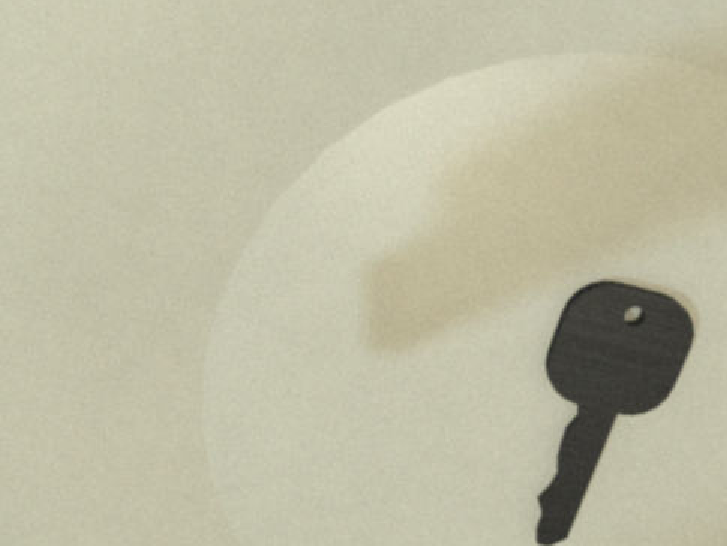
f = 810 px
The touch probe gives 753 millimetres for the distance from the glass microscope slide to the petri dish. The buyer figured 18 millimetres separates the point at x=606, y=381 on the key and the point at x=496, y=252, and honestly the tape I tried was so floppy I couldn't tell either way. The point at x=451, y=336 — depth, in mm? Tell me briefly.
It's roughly 158 millimetres from the lens.

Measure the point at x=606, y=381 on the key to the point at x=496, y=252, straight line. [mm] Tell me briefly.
34 millimetres or so.

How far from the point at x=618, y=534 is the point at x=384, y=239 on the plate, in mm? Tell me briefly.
Estimated: 83 millimetres.

